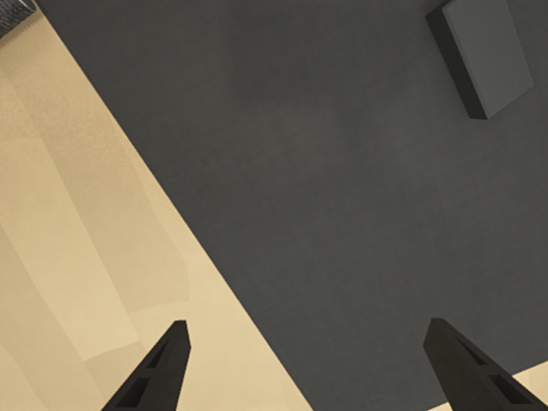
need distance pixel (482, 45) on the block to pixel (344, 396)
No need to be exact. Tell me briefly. Straight line: 0.23 m.
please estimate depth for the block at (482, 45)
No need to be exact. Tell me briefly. About 0.13 m from the camera.
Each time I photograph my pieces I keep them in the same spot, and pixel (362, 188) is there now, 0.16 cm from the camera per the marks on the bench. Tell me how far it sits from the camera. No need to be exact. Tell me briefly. It looks closer to 0.16 m, so I'd double-check that 0.16 cm.
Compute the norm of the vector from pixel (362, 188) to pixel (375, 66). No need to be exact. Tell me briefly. Straight line: 0.06 m.
